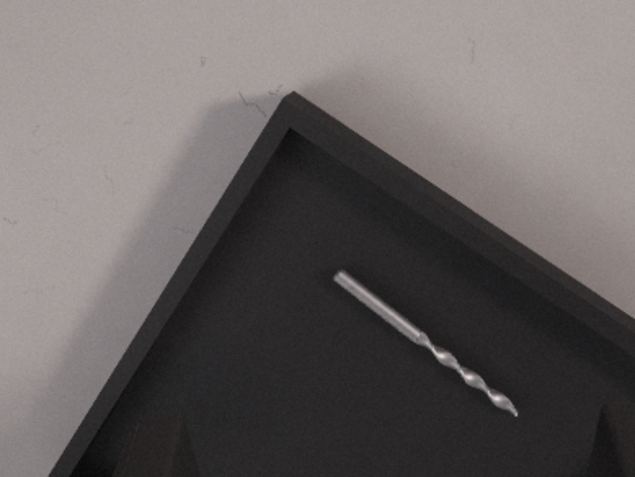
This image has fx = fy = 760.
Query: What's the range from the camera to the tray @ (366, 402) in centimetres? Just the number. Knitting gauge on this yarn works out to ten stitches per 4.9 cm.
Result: 18.3
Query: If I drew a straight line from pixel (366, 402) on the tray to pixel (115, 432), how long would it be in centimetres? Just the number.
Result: 6.5
